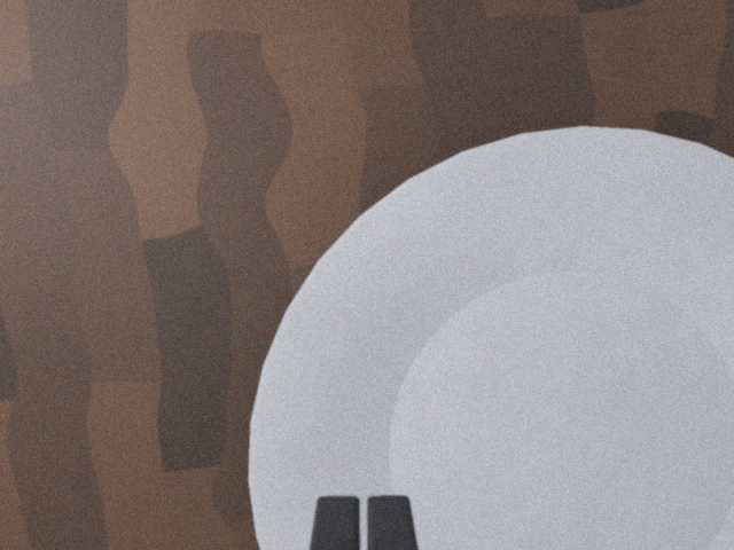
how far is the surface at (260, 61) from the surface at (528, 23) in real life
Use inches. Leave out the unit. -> 4.5
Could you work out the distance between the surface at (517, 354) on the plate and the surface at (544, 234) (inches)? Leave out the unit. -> 2.1
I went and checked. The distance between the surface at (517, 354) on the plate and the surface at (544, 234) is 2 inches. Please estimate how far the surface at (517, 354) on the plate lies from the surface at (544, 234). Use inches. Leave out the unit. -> 2
